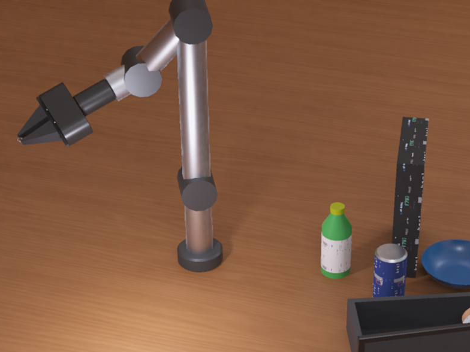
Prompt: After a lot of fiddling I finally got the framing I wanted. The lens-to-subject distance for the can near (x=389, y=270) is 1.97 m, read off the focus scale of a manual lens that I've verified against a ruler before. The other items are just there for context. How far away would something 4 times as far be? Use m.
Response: 7.88 m

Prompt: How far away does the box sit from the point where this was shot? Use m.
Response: roughly 1.99 m

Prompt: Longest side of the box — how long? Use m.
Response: roughly 0.23 m

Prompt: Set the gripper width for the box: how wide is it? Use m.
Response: roughly 0.05 m

